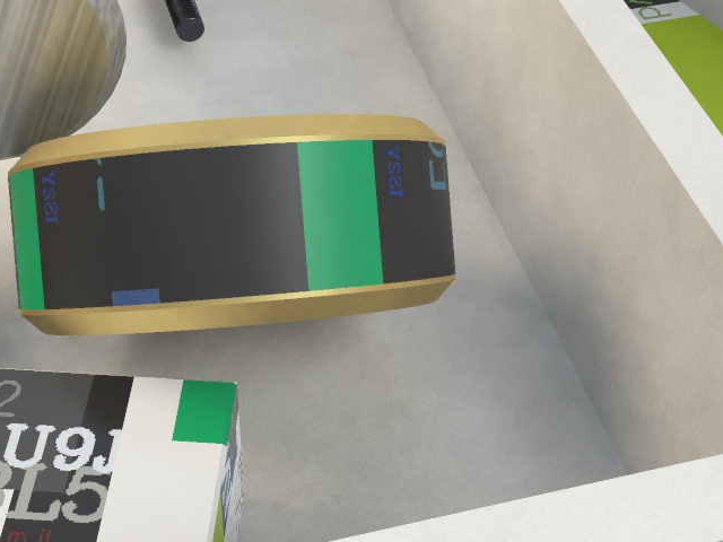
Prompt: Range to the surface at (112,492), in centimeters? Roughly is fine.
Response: 21 centimetres.

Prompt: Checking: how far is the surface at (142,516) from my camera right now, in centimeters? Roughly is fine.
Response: 21 centimetres.

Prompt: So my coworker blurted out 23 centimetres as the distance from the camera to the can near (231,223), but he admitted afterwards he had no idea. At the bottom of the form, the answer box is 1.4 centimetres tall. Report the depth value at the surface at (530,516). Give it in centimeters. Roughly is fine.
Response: 17 centimetres.

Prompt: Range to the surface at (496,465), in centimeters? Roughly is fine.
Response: 26 centimetres.

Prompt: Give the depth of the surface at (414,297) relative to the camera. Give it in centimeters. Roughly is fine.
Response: 23 centimetres.

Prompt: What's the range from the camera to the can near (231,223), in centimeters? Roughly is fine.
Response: 21 centimetres.

